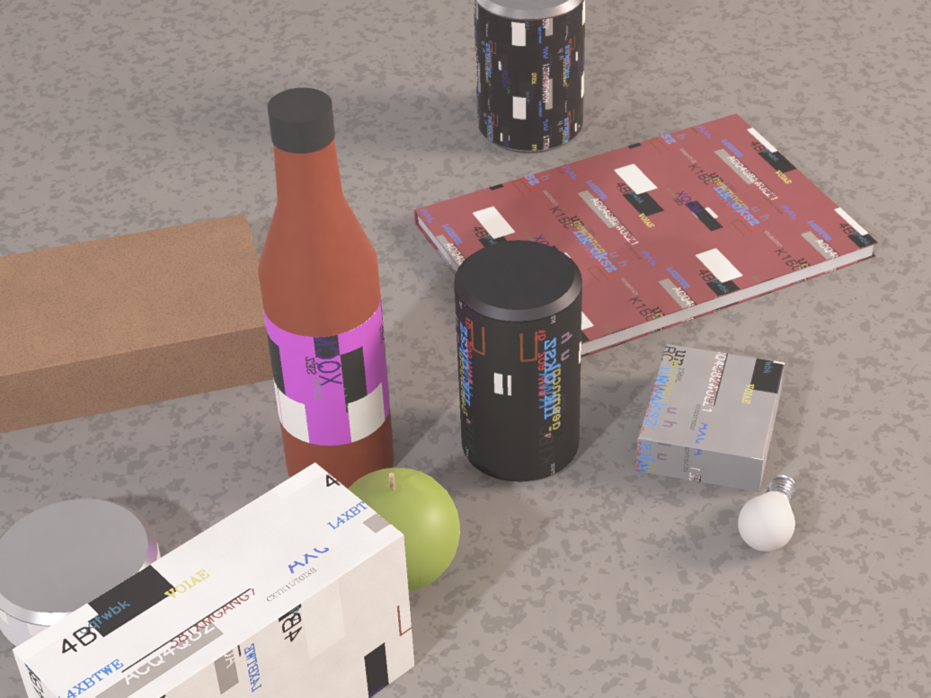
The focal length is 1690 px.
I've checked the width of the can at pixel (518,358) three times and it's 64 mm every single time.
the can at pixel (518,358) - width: 64 mm
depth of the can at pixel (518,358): 863 mm
